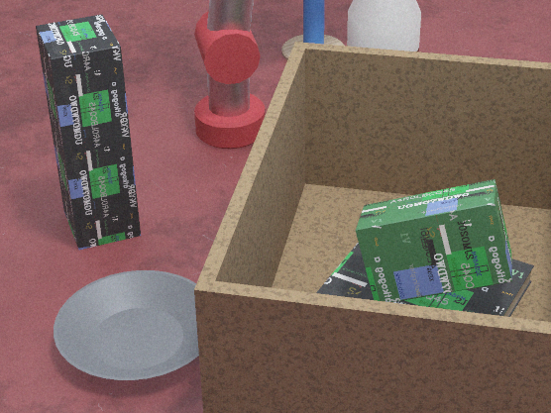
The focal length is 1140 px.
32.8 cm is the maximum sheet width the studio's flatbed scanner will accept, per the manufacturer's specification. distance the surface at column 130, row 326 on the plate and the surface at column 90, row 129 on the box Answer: Approximately 19.3 cm
